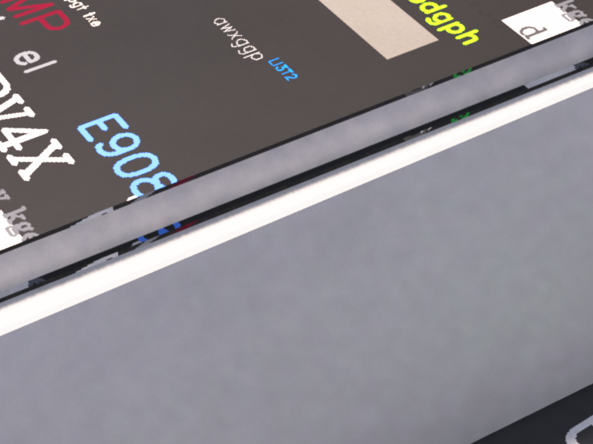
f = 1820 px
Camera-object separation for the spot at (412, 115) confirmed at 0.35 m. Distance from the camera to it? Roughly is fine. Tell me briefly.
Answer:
The camera is 0.35 m from the spot at (412, 115).
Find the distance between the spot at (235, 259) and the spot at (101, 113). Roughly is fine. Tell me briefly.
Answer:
It comes to 0.04 m.
